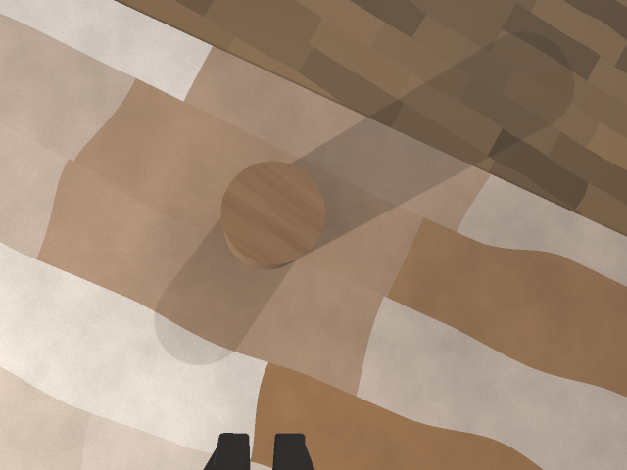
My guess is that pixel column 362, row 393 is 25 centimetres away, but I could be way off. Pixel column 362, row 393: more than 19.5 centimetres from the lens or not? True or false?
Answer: True.
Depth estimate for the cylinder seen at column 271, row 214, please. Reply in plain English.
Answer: Somewhere near 24.9 centimetres.
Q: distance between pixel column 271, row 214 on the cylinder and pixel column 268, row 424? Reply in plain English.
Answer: Around 11.3 centimetres.
